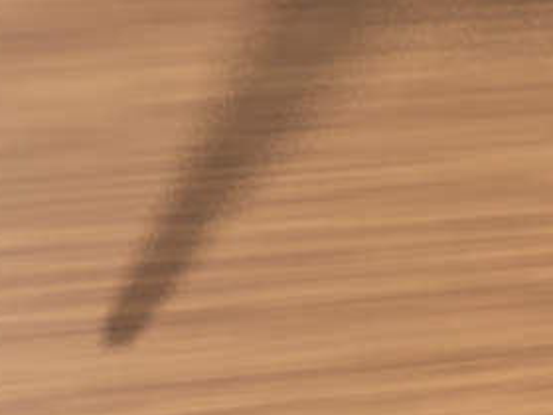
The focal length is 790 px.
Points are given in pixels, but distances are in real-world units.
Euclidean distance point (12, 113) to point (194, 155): 3 cm.
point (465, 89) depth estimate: 13 cm.
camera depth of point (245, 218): 14 cm.
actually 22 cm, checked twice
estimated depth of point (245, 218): 22 cm.
